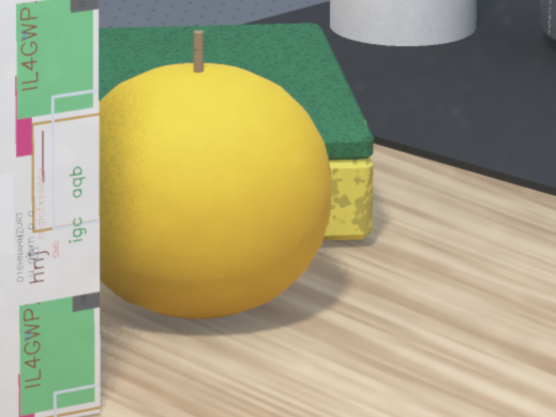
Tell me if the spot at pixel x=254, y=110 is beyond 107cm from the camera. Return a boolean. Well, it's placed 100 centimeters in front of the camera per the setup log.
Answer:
False
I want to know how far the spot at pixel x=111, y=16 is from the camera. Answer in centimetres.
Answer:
376.2cm
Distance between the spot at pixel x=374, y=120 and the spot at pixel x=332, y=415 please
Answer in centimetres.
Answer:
22.5cm
